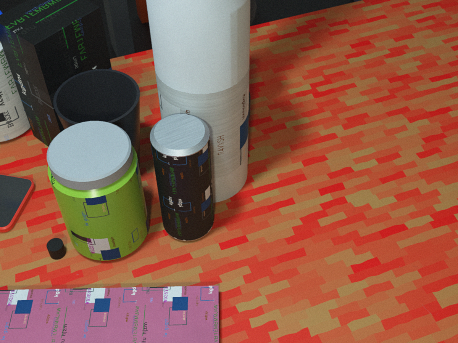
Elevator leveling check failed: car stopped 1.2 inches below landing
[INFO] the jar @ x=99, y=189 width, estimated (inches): 3.1
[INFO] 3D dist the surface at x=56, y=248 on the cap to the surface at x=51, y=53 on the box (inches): 7.5
